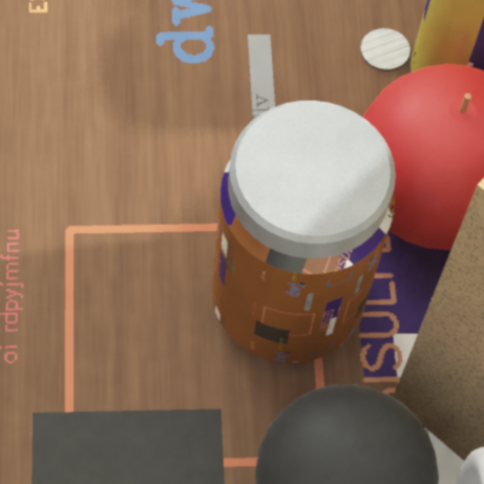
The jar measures 6 centimeters across.
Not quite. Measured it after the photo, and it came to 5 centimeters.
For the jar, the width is 5 centimeters.
